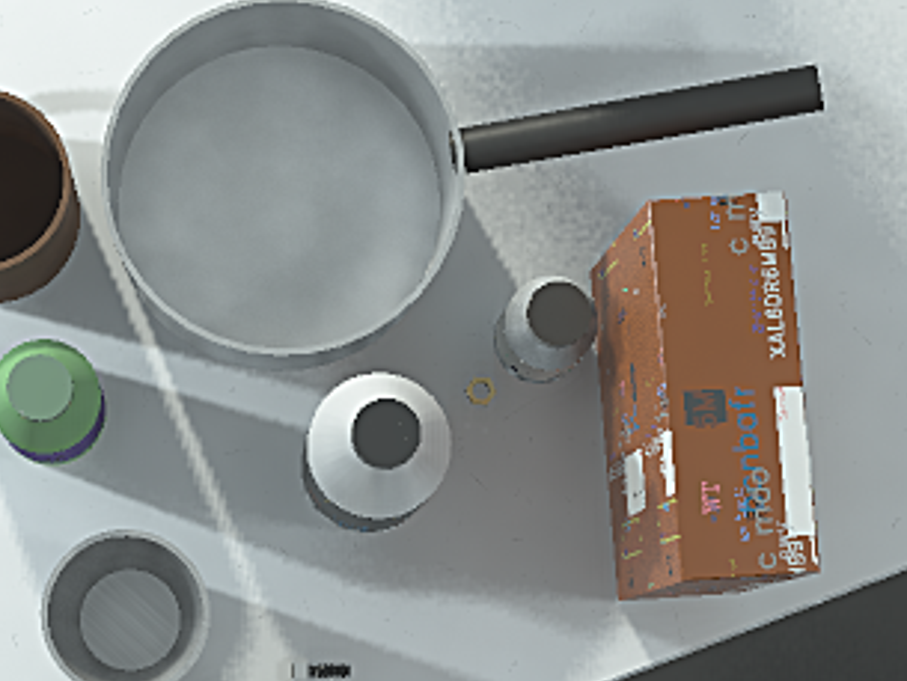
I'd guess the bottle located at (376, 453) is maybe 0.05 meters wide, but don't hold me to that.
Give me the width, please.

around 0.06 meters

